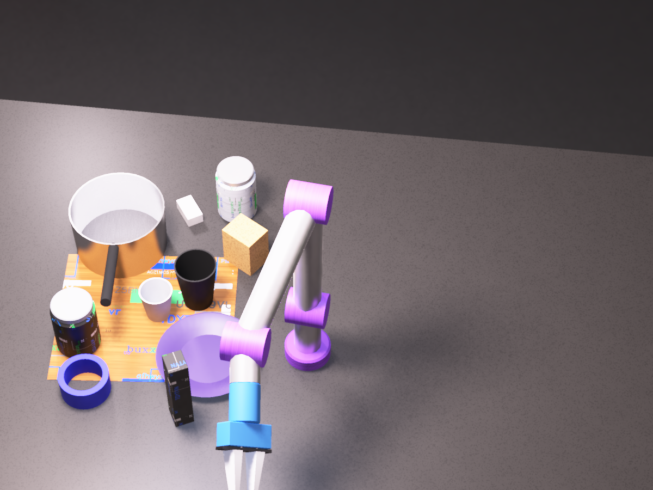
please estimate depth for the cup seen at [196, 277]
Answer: around 3.05 m
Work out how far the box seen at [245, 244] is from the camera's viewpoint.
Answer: around 3.03 m
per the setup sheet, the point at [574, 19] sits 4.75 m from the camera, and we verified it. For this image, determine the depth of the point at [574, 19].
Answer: 4.75 m
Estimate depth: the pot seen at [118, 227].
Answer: around 3.18 m
